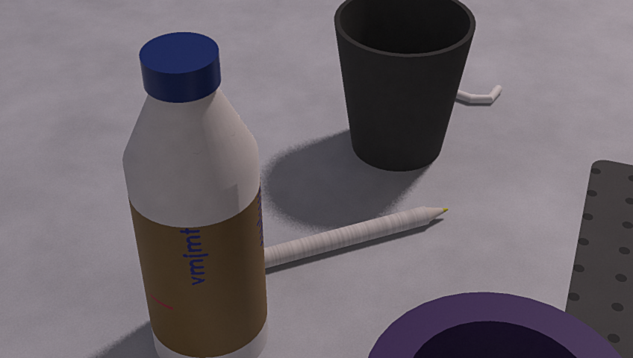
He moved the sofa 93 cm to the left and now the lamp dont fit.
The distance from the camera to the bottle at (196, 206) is 35.5 cm.
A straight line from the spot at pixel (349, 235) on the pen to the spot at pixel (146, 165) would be 15.9 cm long.
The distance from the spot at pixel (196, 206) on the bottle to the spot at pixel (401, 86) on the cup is 17.6 cm.
